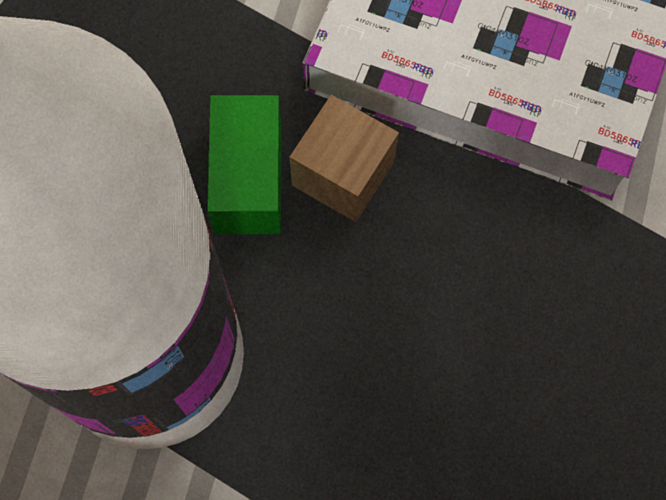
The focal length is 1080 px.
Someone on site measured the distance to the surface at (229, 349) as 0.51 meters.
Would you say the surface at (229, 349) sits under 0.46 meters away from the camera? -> no
